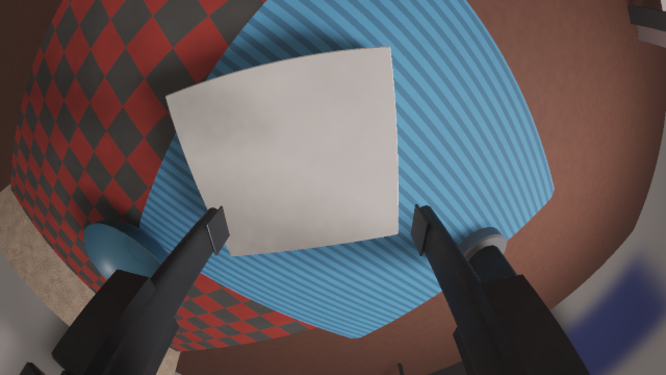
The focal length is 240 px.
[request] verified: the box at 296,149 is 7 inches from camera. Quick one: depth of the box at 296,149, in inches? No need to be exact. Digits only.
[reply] 7
